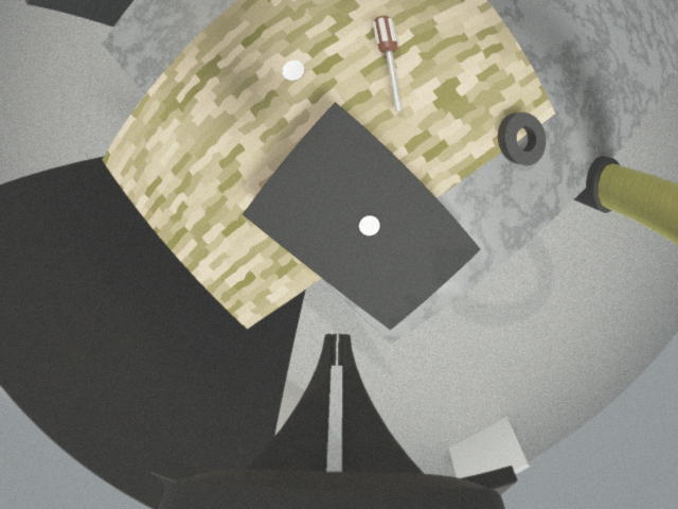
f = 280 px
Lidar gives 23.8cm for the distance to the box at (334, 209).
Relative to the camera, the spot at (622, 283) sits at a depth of 116.5cm.
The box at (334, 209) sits 23.8cm from the camera.
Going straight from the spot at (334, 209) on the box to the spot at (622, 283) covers 213.1cm.
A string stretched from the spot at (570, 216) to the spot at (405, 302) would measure 130.5cm.
